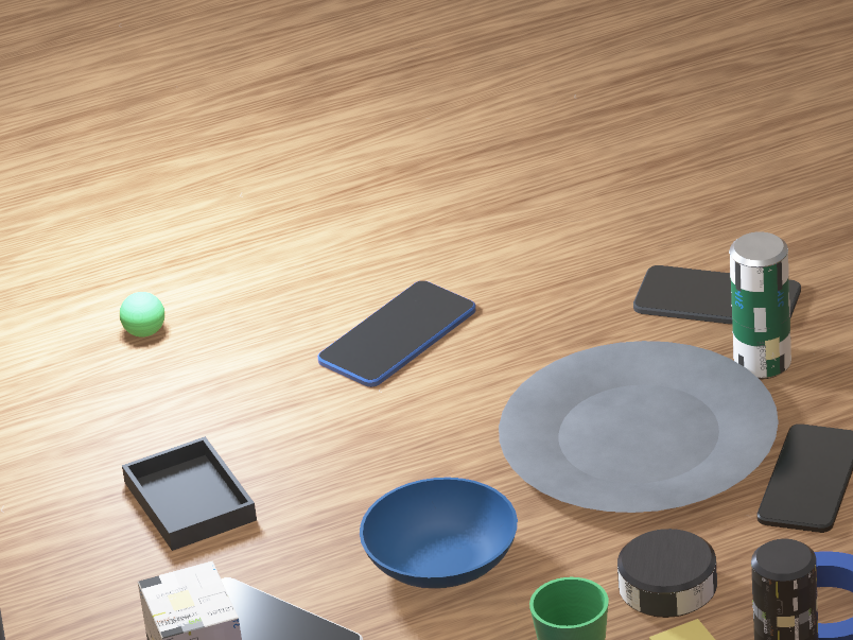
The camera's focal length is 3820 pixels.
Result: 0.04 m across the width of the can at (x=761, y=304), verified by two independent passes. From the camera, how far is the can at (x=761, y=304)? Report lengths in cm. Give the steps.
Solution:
Real size ~ 4.0 cm (given)
Endpoints: (732, 306), (788, 304)
Size in pixels = sqrt((788 - 732)**2 + (306 - 304)**2) = 56 px
Depth = focal length * real size / size in pixels = 3820 * 4.0 / 56 = 272.9 cm
